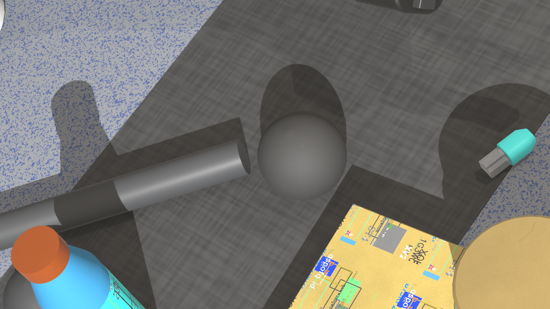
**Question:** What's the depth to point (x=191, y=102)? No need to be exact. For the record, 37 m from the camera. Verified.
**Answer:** I think there's been a mix-up: it looks like 37 inches, not 37 m.

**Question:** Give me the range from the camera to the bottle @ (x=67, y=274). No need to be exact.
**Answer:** 30 inches

